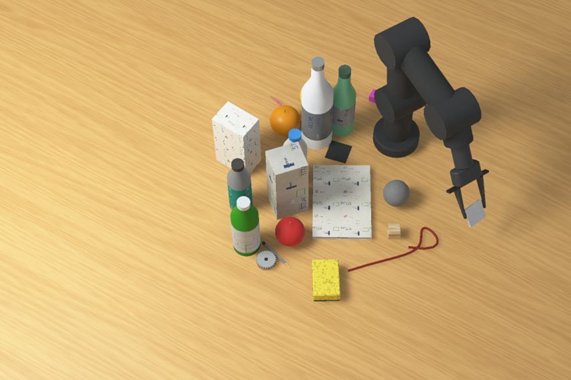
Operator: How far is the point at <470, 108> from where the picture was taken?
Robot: about 2.57 m
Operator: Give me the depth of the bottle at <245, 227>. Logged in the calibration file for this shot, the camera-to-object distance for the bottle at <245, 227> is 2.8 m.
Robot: 2.8 m
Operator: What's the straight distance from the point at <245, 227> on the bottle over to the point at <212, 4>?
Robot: about 0.84 m
